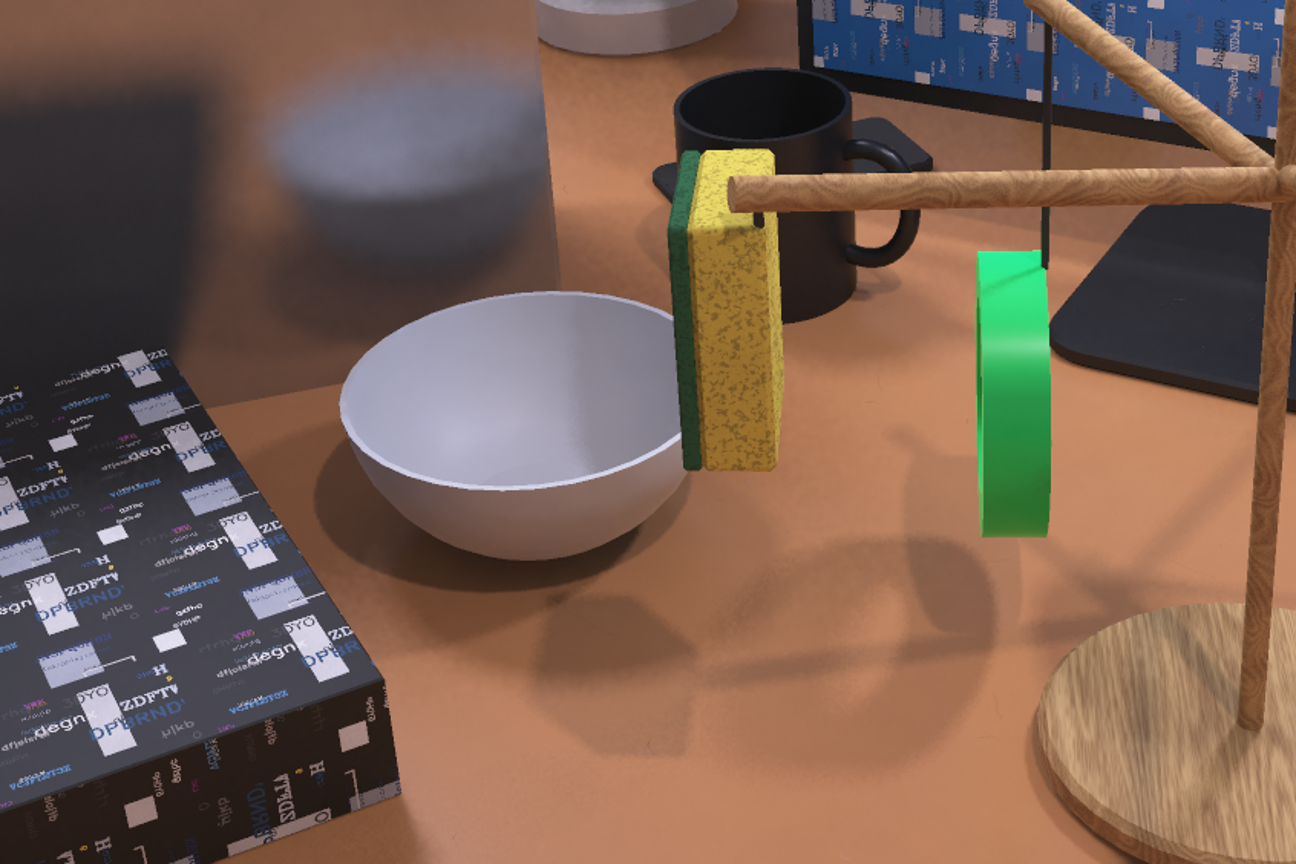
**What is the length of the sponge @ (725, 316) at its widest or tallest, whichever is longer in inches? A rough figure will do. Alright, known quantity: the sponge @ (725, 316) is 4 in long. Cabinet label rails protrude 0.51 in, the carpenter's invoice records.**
The span of the sponge @ (725, 316) along its longest direction is 4 in.

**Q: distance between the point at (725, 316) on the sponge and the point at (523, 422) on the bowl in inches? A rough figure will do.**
A straight line from the point at (725, 316) on the sponge to the point at (523, 422) on the bowl would be 13 in long.

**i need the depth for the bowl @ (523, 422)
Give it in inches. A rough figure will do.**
The camera is separated from the bowl @ (523, 422) by 41 in.

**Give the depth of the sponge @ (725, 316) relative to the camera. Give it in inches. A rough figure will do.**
The distance between the lens and the sponge @ (725, 316) is 28 in.

